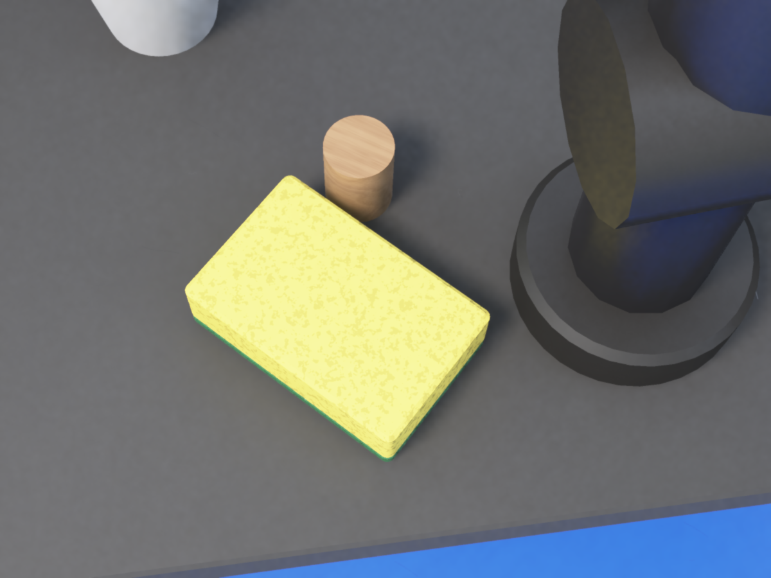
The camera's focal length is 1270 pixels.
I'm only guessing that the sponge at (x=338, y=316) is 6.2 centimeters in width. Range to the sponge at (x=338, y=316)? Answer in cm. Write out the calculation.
True span ≈ 7.9 cm
Opposite edges: (282, 385), (389, 242)
Apparent span = √((389 - 282)² + (385 - 242)²) = 179 px
Depth = focal length × true span / apparent span = 1270 × 7.9 / 179 = 56.1 cm
